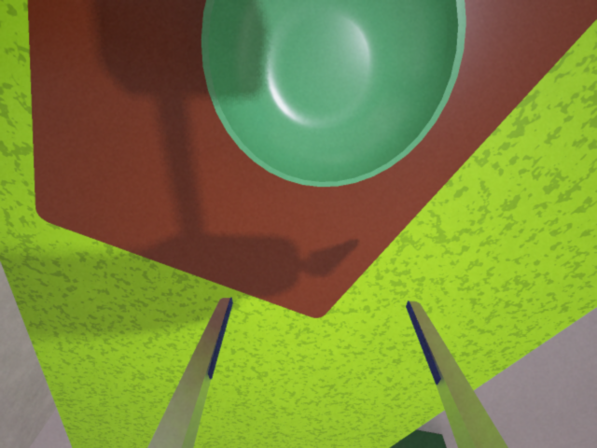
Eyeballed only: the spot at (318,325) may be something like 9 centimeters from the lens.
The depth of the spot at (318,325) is 28 centimeters.
